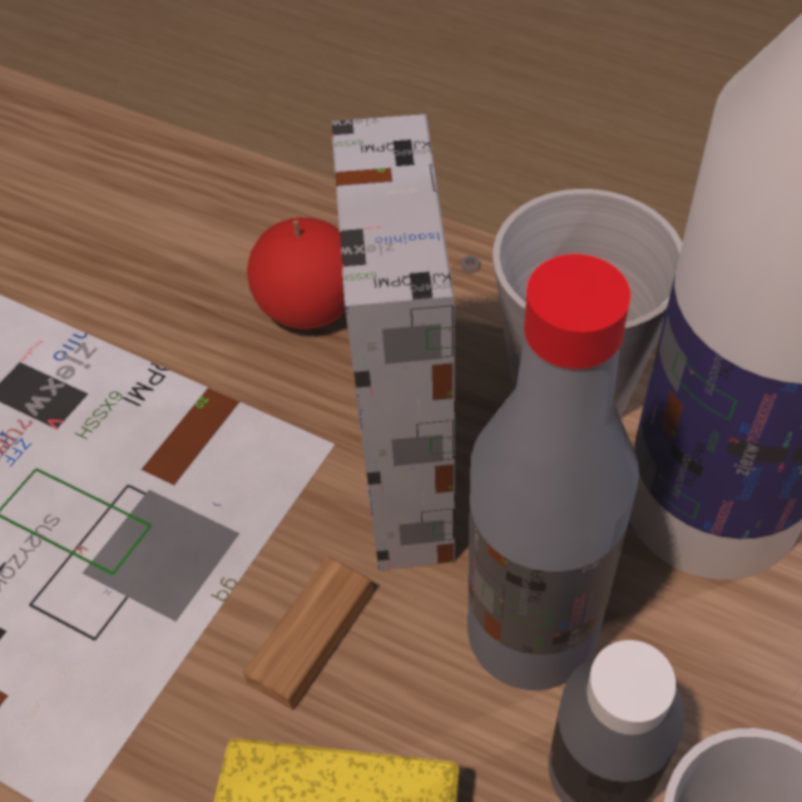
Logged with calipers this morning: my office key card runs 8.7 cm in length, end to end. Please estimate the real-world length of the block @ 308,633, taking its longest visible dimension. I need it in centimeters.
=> 6.6 cm
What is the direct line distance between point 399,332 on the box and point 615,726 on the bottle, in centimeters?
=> 15.8 cm
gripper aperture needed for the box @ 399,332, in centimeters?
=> 3.6 cm
